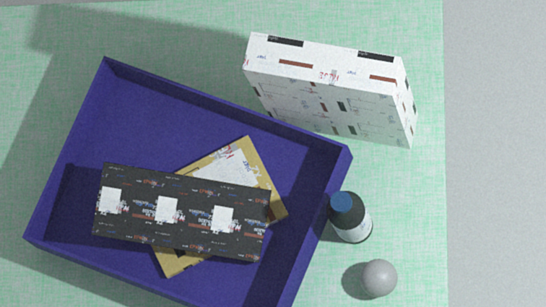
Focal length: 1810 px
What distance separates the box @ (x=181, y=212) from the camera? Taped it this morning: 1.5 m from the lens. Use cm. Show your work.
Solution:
Distance from the camera ≈ 150.0 cm (as stated)
There's nothing to calculate: the depth is 150.0 cm.
